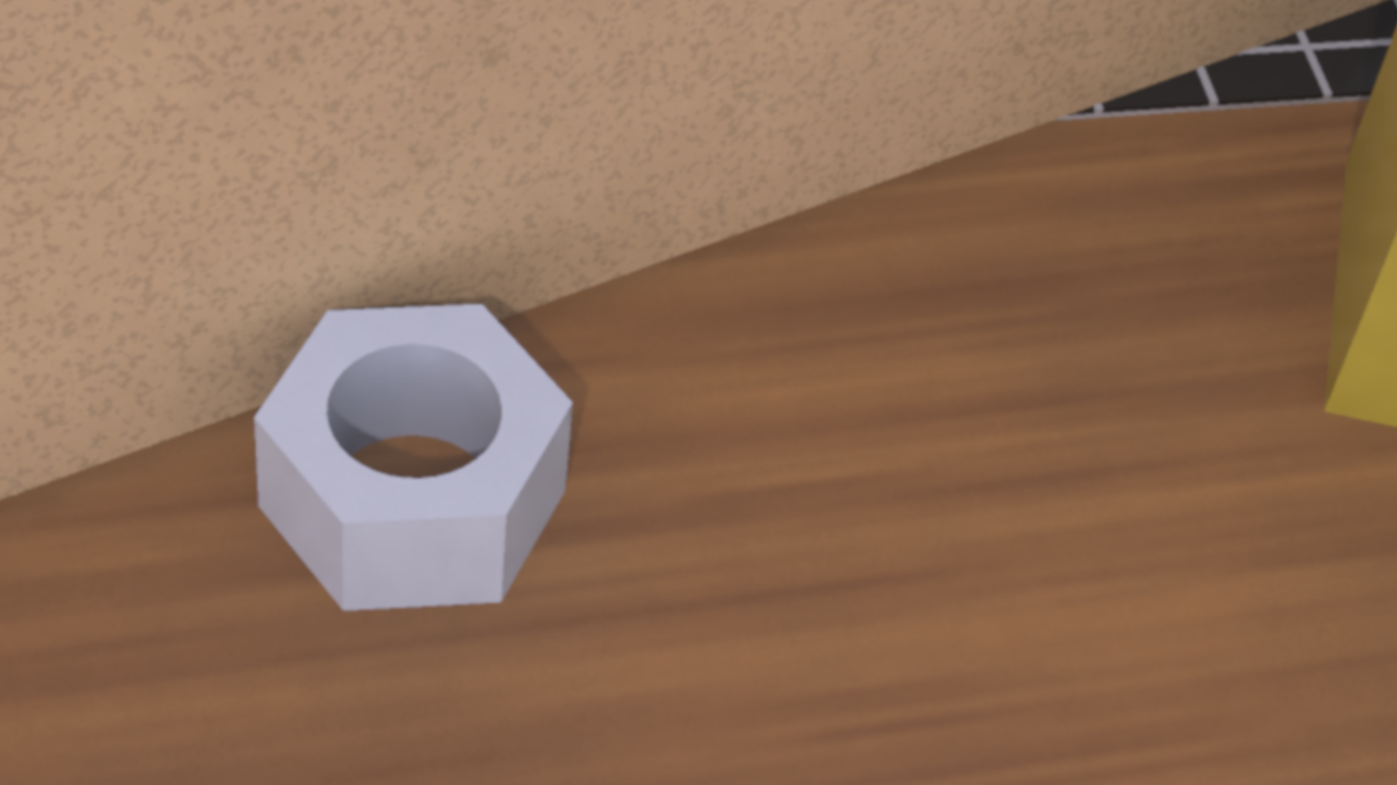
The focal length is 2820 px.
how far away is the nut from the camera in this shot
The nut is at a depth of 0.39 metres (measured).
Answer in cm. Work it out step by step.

Depth ~ 39.0 cm (your figure)
Answer: 39.0 cm
